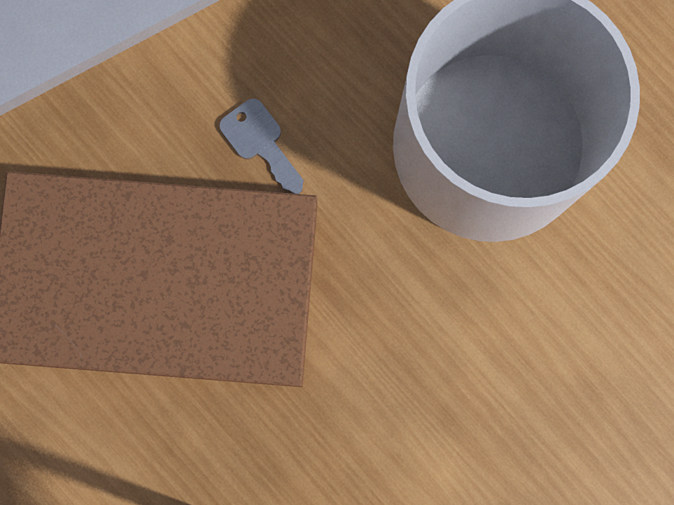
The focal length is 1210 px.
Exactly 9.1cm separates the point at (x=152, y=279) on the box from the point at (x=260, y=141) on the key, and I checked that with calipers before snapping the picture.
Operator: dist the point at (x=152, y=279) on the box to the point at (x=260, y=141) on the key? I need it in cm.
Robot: 9.1cm.
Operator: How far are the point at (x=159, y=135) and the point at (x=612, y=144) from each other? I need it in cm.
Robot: 22.8cm.
